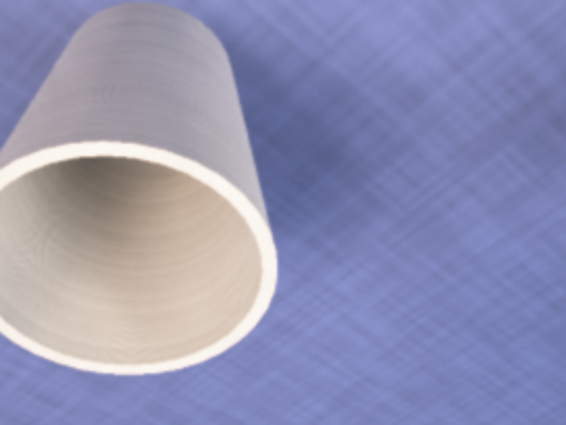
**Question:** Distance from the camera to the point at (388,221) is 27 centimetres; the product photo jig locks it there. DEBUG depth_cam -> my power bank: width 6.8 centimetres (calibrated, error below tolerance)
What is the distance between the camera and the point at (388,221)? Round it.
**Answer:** 27 centimetres.

